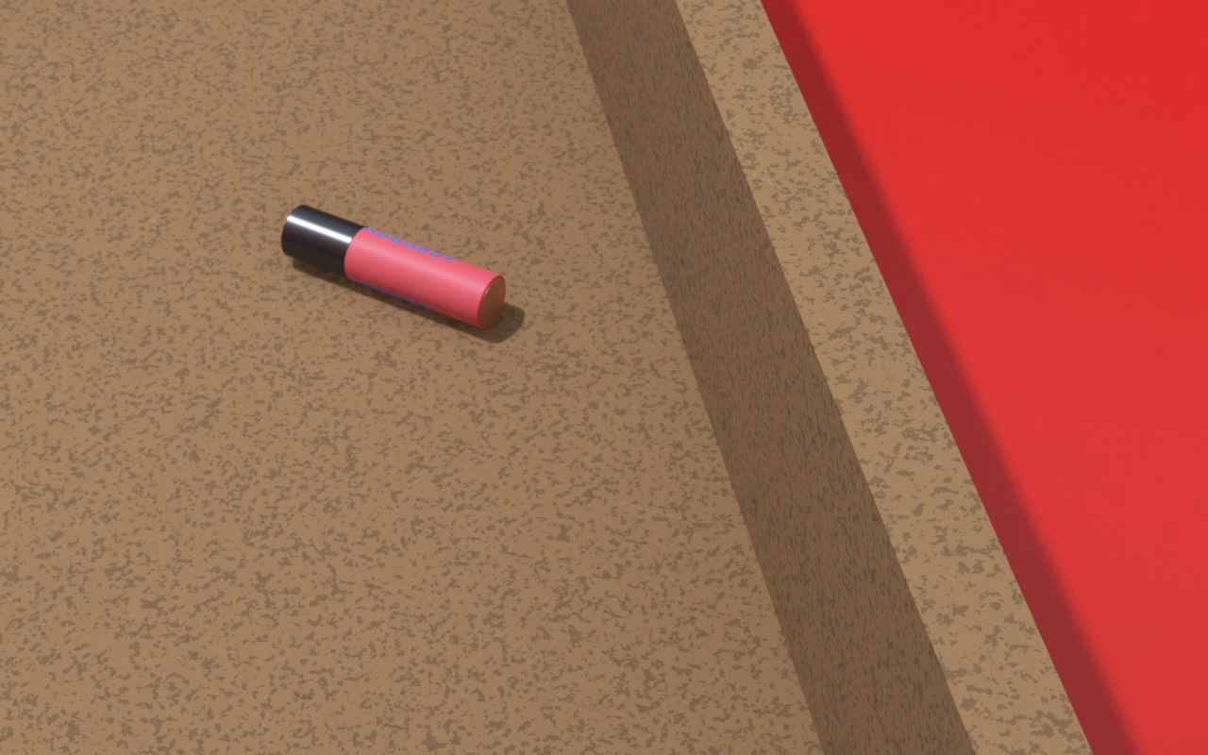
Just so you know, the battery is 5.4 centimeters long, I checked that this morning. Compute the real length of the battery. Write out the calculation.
Physical size = 5.4 cm (as stated)
Answer: 5.4 cm
